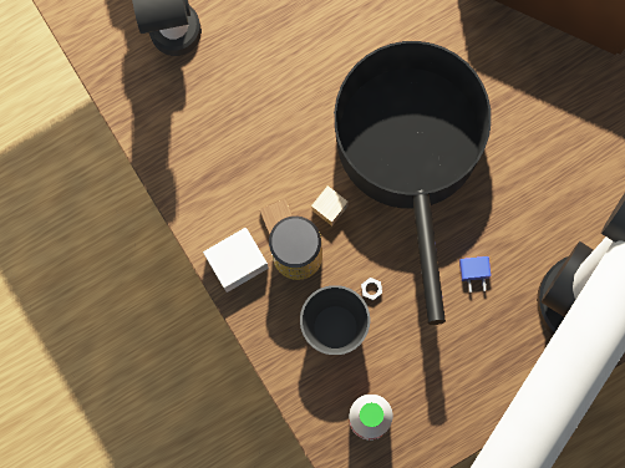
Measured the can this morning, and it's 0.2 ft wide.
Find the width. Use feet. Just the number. 0.2
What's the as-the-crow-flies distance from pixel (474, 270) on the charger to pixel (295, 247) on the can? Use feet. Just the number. 0.8
